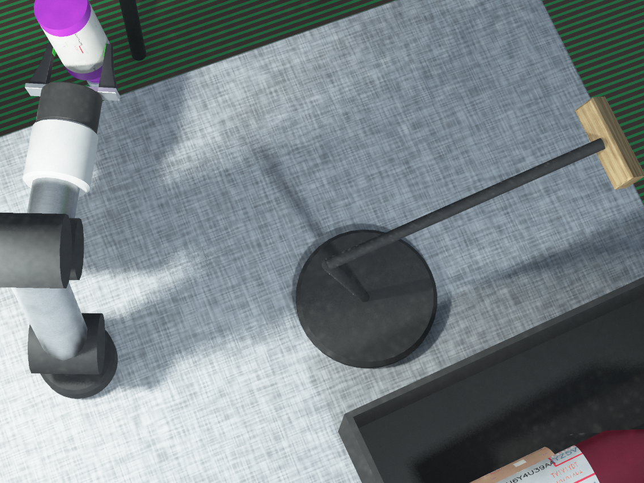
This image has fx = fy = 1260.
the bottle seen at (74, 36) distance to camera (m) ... 1.3
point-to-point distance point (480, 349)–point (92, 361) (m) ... 0.4
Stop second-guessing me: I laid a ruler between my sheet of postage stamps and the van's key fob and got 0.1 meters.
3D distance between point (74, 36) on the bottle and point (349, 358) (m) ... 0.5
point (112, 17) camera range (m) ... 2.4
